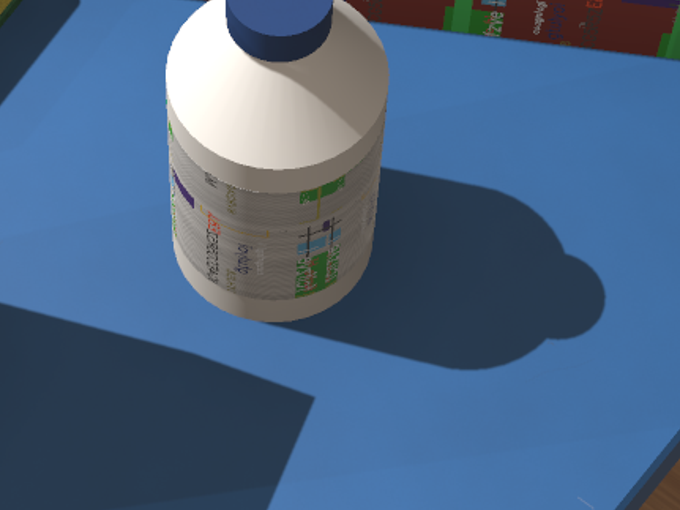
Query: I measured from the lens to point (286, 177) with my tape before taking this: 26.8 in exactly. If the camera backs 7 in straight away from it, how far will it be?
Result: 33.8 in
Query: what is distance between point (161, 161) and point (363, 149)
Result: 4.4 in
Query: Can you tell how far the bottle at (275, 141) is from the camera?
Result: 26.5 in
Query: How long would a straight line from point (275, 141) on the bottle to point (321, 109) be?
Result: 0.6 in
